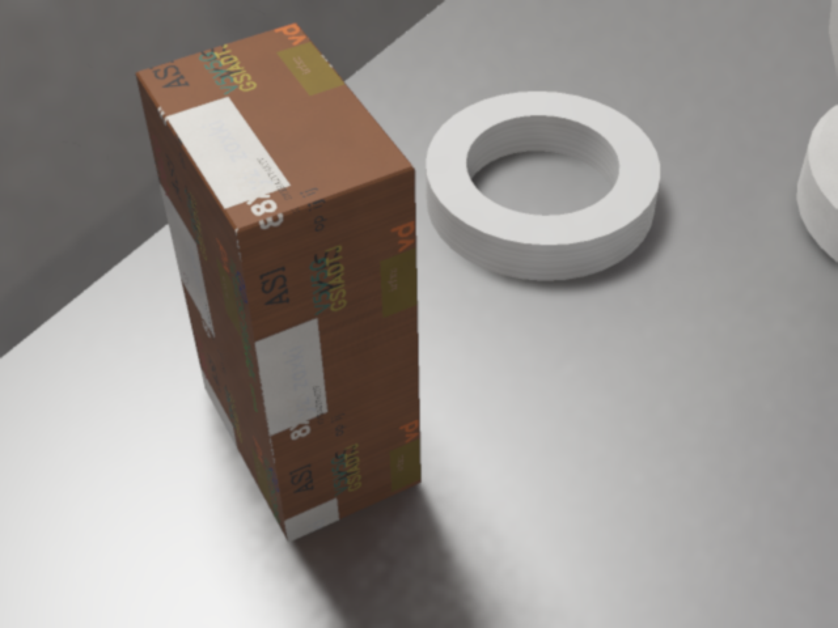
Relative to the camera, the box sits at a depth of 0.398 meters.
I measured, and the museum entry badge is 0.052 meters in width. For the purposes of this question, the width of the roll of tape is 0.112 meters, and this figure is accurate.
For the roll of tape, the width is 0.112 meters.
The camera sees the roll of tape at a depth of 0.587 meters.
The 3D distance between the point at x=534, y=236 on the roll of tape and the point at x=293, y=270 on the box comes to 0.211 meters.
